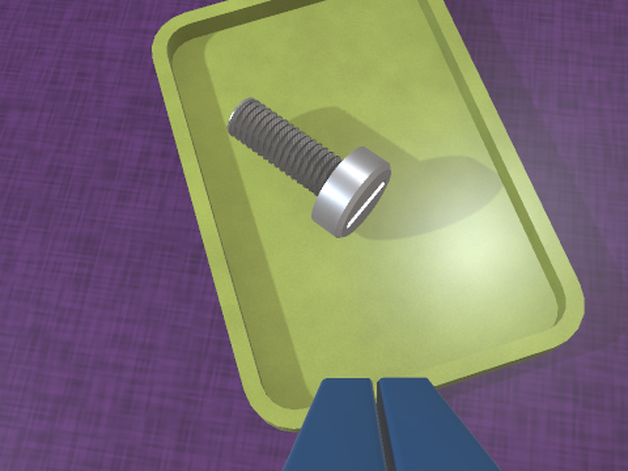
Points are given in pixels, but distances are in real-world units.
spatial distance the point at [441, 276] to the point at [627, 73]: 138 mm
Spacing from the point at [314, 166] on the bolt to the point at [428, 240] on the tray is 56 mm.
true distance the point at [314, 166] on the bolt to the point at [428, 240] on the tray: 56 mm
